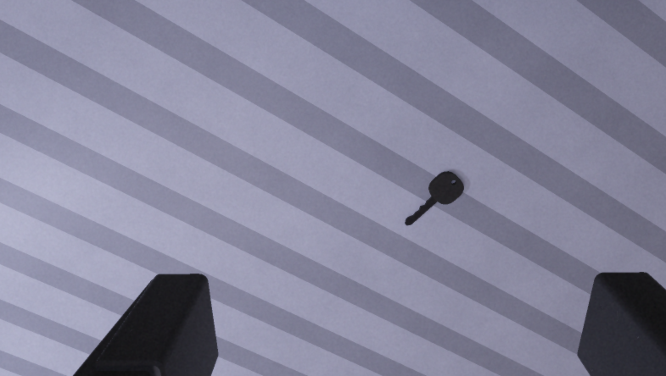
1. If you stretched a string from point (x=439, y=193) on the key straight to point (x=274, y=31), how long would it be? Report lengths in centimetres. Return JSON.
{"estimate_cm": 16.7}
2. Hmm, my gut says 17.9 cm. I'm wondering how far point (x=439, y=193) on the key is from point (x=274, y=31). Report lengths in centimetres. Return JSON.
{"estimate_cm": 16.7}
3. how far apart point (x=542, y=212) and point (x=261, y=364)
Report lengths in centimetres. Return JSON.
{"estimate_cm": 27.8}
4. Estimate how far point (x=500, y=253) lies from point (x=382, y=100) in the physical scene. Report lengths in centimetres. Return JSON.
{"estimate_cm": 16.3}
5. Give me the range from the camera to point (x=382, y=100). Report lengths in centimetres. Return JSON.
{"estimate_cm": 32.1}
